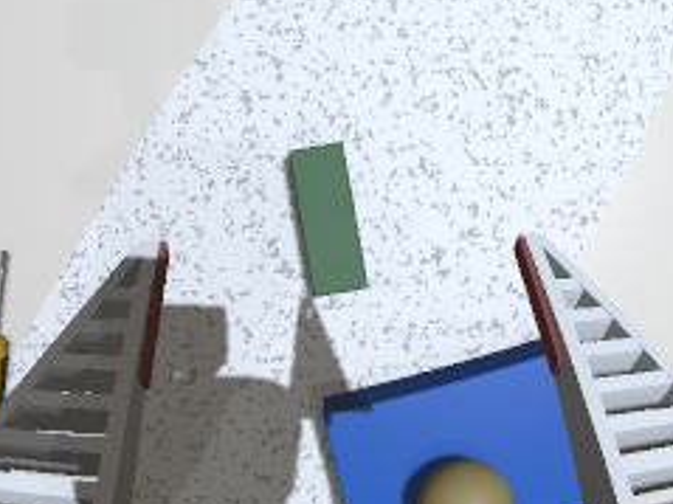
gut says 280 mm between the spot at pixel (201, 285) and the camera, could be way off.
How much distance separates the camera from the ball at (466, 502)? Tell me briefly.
257 mm from the camera.
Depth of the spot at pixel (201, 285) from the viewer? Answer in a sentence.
Its depth is about 328 mm.
